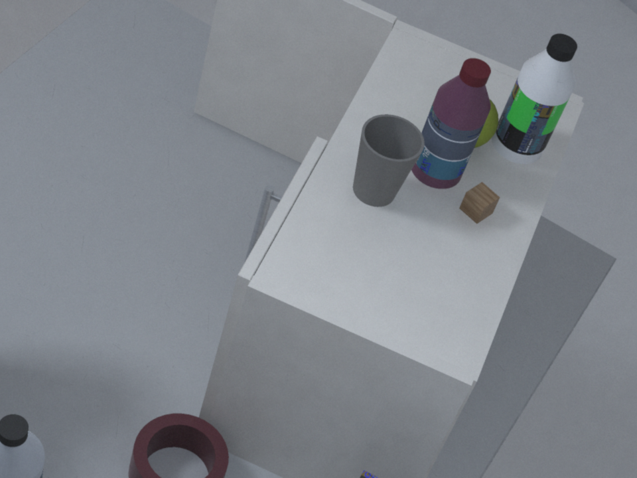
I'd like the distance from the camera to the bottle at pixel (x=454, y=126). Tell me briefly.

Depth: 1.51 meters.

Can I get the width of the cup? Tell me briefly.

roughly 0.06 meters

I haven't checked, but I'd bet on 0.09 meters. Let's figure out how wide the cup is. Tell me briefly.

Close to 0.06 meters.

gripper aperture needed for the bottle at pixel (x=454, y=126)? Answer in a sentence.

I'd put it at 0.06 meters.

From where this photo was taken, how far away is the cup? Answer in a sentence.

That's 1.49 meters.

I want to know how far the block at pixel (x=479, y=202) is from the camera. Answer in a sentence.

The depth is 1.54 meters.

